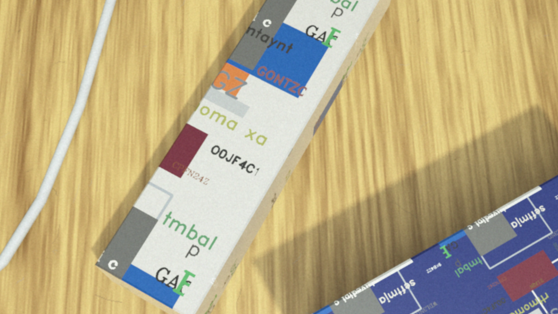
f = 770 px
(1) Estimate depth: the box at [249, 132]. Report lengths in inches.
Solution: 12.9 in
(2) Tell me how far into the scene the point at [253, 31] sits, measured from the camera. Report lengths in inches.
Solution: 13.5 in
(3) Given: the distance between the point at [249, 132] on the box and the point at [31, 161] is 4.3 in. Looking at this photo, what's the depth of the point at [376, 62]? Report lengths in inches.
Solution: 14.8 in
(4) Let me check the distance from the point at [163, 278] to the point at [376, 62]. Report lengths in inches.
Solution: 5.9 in
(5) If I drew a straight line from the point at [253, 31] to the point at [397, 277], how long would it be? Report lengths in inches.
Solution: 5.6 in
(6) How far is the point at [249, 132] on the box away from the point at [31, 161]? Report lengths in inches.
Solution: 4.3 in
